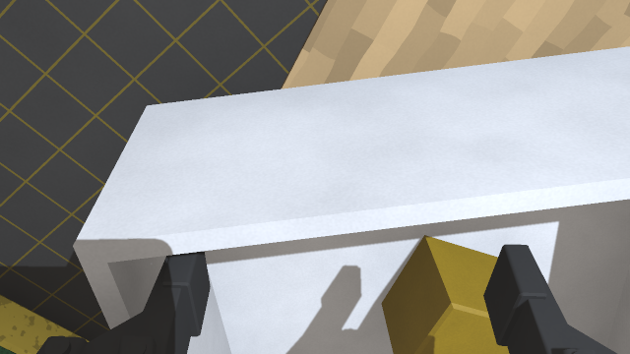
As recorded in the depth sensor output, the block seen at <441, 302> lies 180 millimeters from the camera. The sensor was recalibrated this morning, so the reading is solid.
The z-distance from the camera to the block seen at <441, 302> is 180 millimeters.
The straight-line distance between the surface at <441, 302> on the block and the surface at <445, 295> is 3 millimeters.
